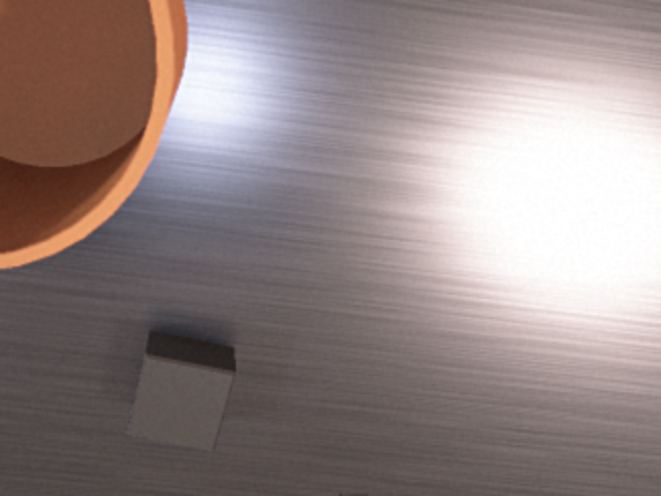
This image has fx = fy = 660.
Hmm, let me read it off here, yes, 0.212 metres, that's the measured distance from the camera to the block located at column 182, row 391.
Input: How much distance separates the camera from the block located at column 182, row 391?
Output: 0.212 metres
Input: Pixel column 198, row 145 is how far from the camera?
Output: 0.203 metres
